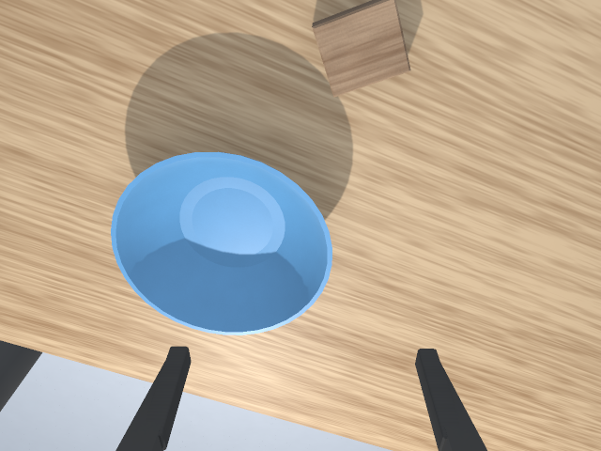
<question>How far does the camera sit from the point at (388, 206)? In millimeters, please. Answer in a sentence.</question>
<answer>The distance between the lens and the point at (388, 206) is 286 millimetres.</answer>
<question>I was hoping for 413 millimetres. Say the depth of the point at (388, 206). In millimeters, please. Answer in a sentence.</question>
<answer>The camera sees the point at (388, 206) at a depth of 286 millimetres.</answer>
